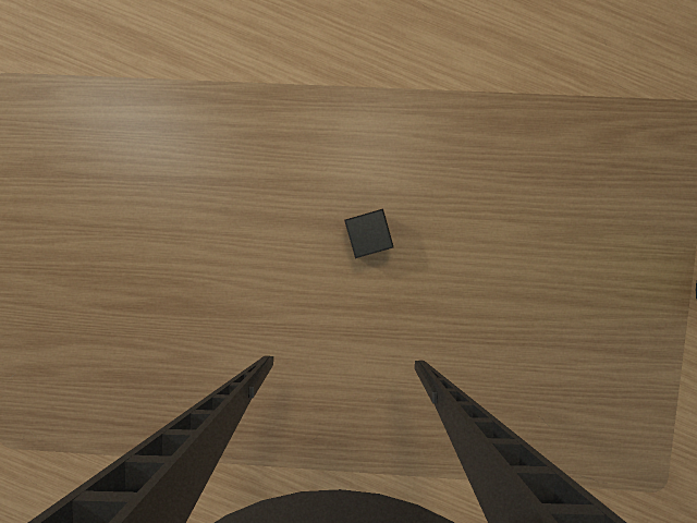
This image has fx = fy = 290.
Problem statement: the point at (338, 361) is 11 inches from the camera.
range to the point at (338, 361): 11 inches
